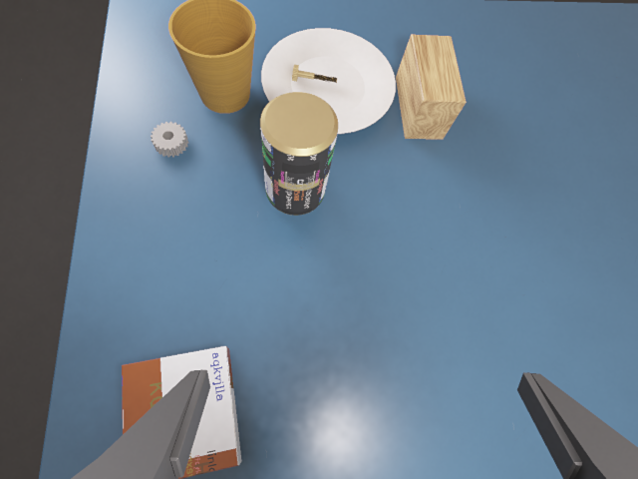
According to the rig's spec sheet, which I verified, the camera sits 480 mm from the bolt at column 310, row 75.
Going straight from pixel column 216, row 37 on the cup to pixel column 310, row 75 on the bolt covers 114 mm.
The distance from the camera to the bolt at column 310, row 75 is 480 mm.
